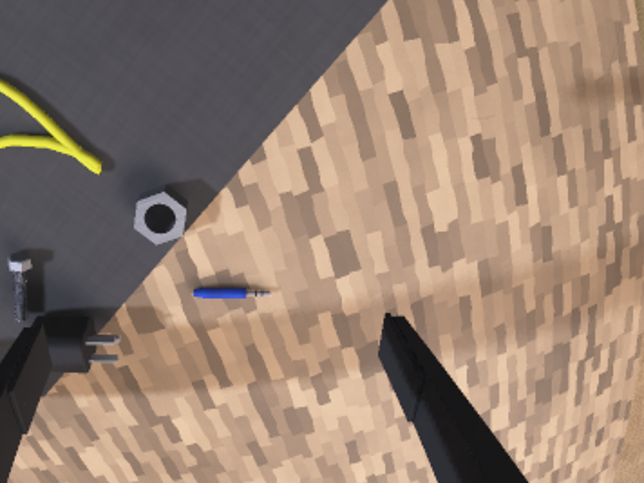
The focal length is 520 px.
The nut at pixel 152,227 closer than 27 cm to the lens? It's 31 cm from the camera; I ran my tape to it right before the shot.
Nope
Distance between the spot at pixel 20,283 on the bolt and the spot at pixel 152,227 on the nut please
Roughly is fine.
10 cm
